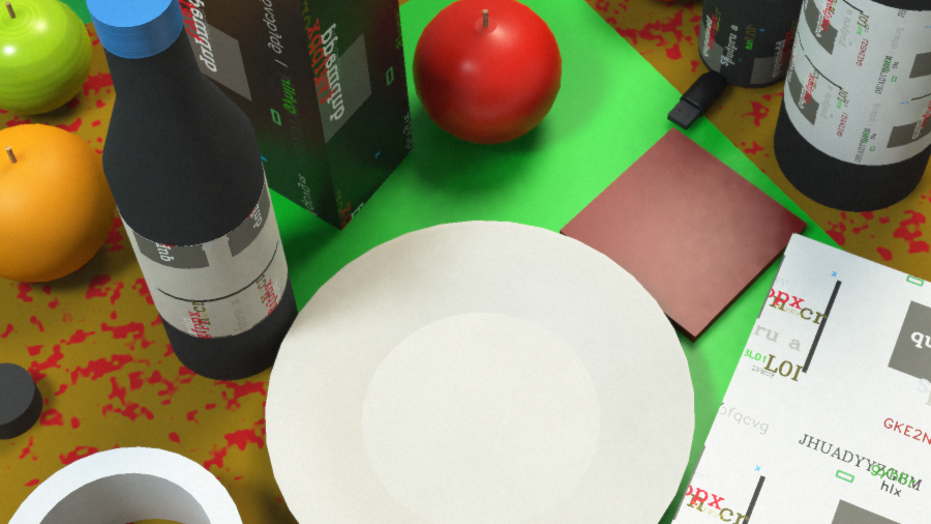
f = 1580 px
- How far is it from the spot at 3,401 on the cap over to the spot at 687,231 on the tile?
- 32.1 centimeters
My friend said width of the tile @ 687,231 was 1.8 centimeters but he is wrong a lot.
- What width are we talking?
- 8.4 centimeters
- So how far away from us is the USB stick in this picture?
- 79.1 centimeters
